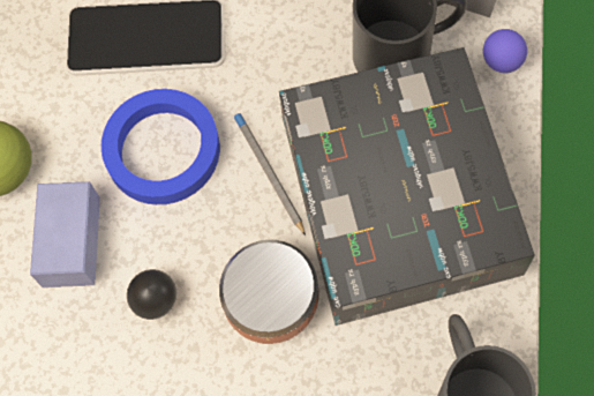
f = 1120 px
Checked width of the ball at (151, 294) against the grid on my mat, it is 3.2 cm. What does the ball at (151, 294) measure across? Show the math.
Actual size = 3.2 cm (given)
Answer: 3.2 cm
